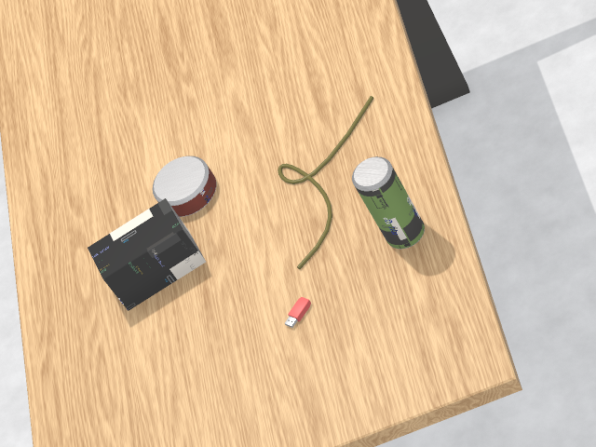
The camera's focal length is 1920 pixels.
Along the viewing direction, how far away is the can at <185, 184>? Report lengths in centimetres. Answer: about 264 centimeters
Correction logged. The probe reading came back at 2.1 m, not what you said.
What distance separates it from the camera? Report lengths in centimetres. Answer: 210 centimeters
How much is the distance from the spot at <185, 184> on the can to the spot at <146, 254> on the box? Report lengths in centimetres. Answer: about 12 centimeters
